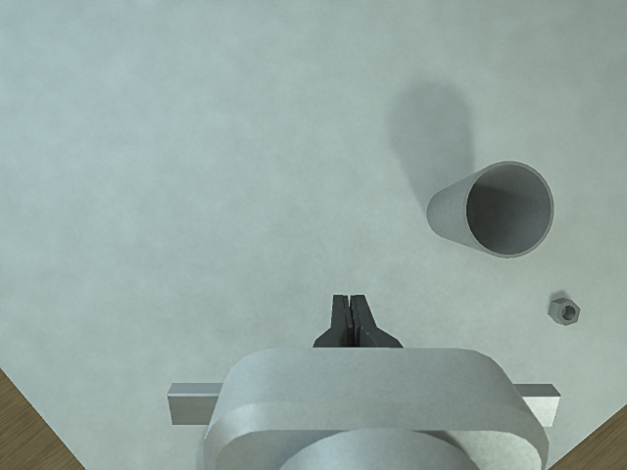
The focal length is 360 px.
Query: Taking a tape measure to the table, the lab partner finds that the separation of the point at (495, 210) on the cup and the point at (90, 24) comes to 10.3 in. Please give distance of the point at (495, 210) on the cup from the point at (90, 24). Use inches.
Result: 10.3 in
